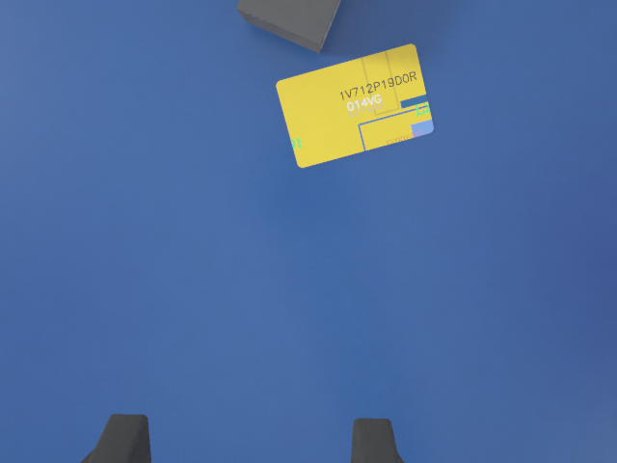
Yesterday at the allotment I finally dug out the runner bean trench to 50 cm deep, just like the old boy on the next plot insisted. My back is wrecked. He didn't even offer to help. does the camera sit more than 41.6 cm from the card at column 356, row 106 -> No.
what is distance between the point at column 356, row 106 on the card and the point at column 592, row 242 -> 17.3 cm.
